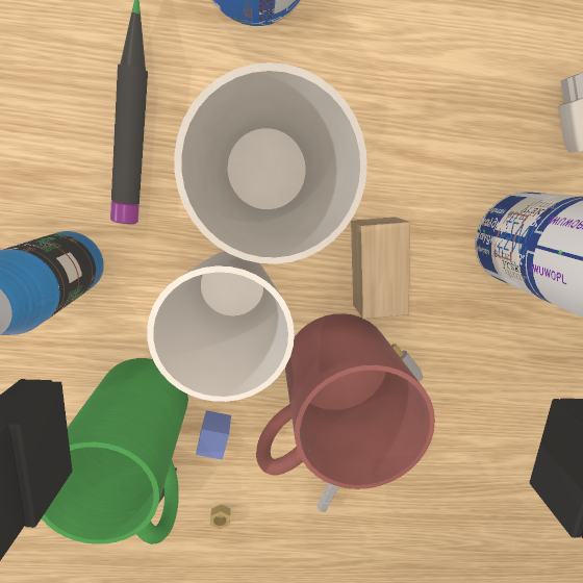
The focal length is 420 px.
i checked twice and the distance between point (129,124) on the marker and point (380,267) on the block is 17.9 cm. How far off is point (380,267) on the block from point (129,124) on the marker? A straight line from point (129,124) on the marker to point (380,267) on the block would be 17.9 cm long.
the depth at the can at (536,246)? The distance from the camera to the can at (536,246) is 23.7 cm.
